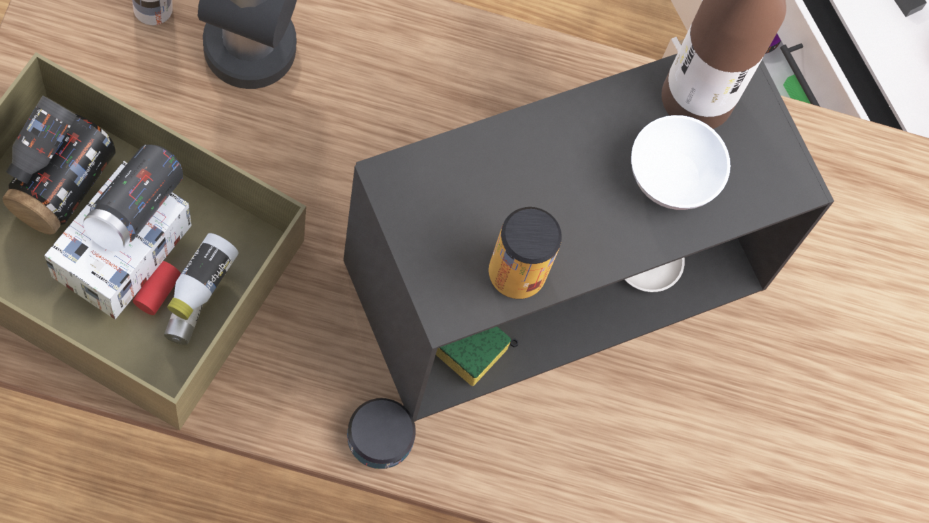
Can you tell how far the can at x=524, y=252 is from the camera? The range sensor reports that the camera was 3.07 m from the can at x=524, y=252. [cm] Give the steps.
Distance from the camera ≈ 307.0 cm (as stated)
So the depth is 307.0 cm.
